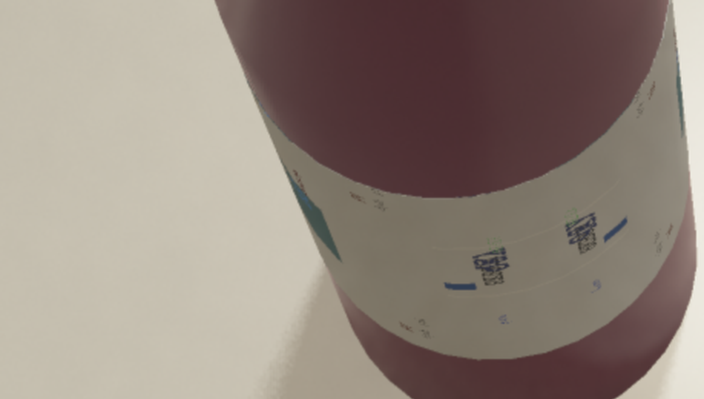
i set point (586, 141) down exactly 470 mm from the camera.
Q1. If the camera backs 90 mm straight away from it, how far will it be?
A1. 560 mm

